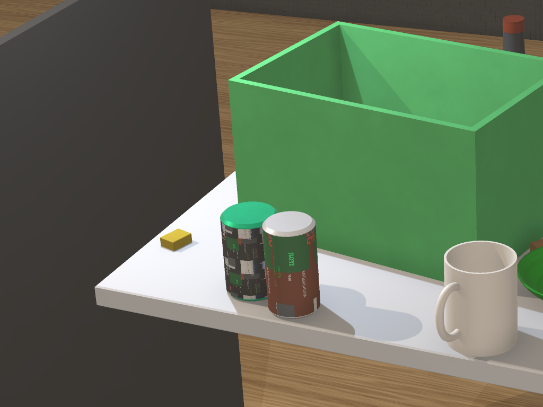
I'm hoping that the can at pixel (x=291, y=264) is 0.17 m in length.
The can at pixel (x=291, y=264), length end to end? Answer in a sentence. The overall length of the can at pixel (x=291, y=264) works out to 0.13 m.
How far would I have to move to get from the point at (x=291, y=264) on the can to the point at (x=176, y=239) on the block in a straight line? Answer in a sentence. Measured in 3D, the distance from the point at (x=291, y=264) on the can to the point at (x=176, y=239) on the block is 0.28 m.
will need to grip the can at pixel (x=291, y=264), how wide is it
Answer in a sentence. The width of the can at pixel (x=291, y=264) is 0.07 m.
